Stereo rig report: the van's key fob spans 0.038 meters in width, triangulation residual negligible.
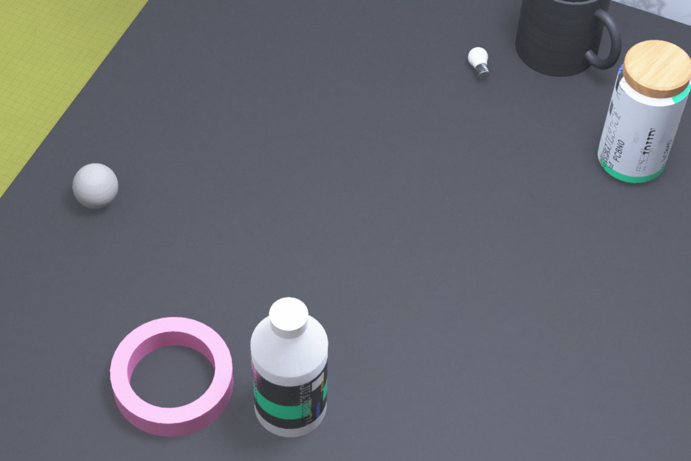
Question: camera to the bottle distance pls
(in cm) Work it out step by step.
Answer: Actual span ≈ 6.1 cm
Edges: (251, 367), (327, 367)
Apparent span = 327 - 251 = 76 px
Focal length ≈ 1440 px
Depth = focal length × actual span / apparent span = 1440 × 6.1 / 76 = 115.6 cm
